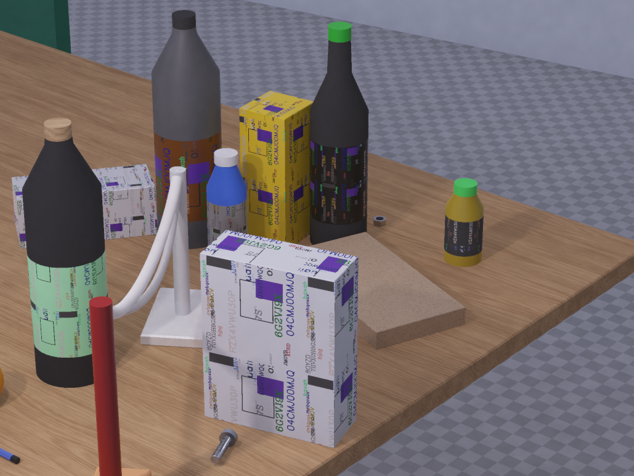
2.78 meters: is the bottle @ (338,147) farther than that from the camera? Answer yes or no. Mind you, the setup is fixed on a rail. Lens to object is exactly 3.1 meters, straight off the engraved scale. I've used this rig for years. yes
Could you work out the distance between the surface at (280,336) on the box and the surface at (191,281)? 0.53 meters
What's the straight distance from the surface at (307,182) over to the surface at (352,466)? 1.44 meters
